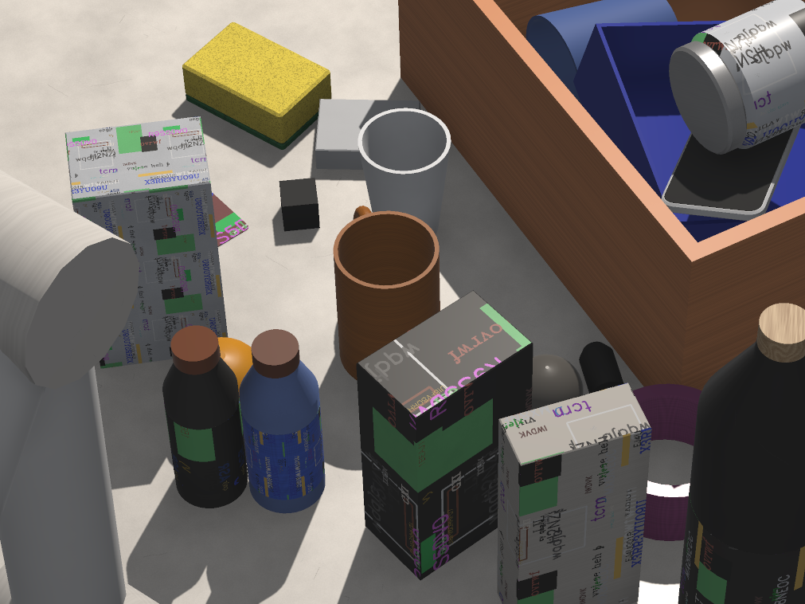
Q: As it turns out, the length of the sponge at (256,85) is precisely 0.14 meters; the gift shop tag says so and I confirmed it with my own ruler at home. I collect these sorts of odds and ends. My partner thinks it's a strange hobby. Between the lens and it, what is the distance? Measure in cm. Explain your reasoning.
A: Real span = 14.0 cm (as stated)
Edges: (196, 52), (318, 116)
Apparent span = √((318 - 196)² + (116 - 52)²) = 138 px
Focal length ≈ 2570 px
Depth = focal length × real span / apparent span = 2570 × 14.0 / 138 = 260.7 cm
